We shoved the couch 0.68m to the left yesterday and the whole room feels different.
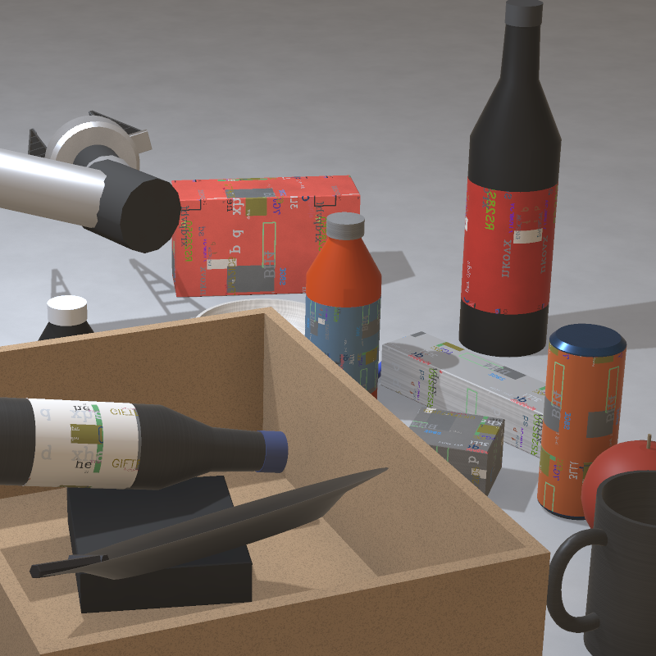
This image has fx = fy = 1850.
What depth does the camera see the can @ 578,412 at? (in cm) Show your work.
Real size: about 5.2 cm
Edge pixels: (543, 418), (619, 424)
Size in pixels = sqrt((619 - 543)^2 + (424 - 418)^2) = 76 px
Distance = focal length * real size / size in pixels = 1850 * 5.2 / 76 = 126.6 cm
